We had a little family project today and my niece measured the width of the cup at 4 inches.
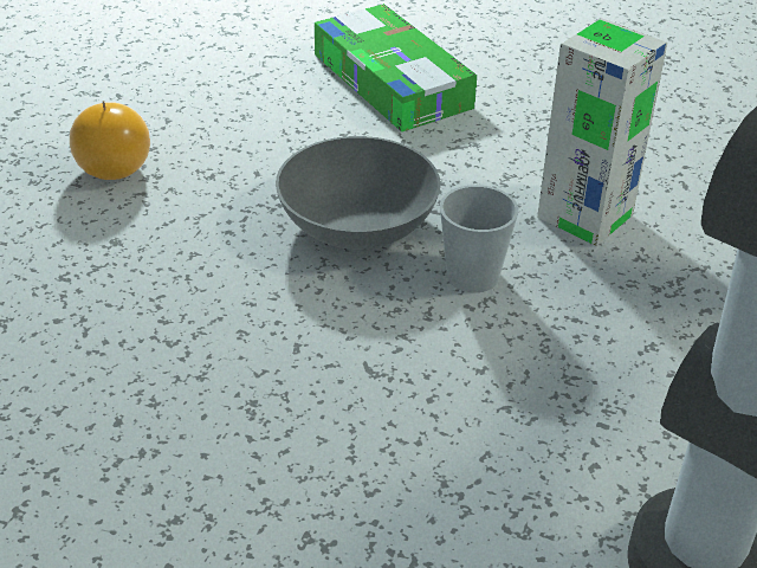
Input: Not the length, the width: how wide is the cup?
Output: 4 inches.
